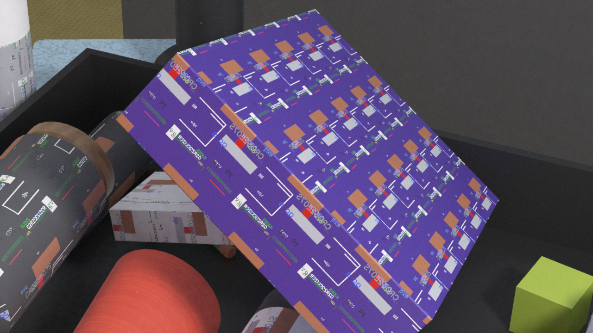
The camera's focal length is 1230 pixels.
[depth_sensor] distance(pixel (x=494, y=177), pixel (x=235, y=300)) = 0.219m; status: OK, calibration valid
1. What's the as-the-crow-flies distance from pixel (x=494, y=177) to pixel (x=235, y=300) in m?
0.219m
